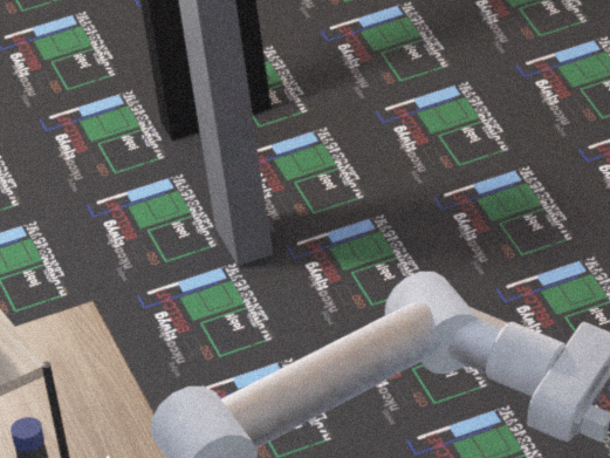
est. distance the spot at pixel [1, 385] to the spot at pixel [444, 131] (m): 2.17
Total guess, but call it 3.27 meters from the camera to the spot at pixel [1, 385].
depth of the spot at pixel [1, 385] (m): 3.56
